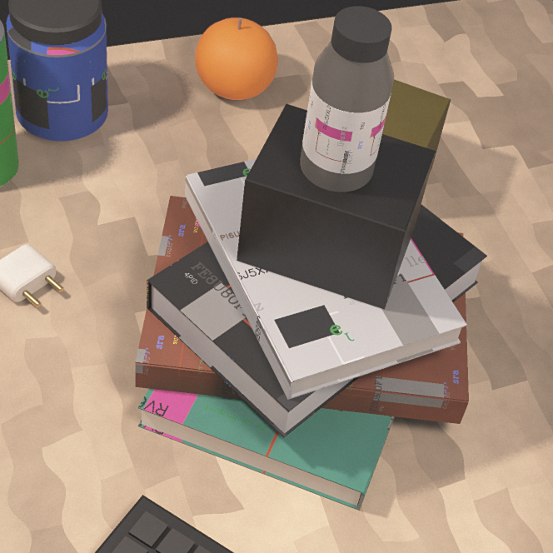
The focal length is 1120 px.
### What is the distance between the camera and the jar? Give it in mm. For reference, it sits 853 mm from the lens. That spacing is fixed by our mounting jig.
853 mm

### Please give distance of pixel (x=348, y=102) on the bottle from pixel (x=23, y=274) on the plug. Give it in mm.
Around 314 mm

